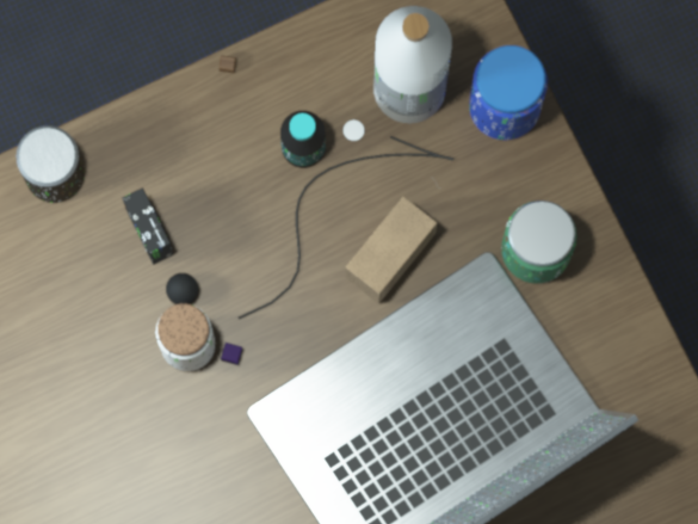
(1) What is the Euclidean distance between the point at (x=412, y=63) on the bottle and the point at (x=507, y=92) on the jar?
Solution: Around 0.5 ft, point to point.
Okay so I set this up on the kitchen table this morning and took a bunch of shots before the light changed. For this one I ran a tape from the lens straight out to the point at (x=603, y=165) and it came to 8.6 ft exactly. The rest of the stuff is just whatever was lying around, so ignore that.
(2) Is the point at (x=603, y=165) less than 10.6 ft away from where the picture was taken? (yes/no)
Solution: Yes.
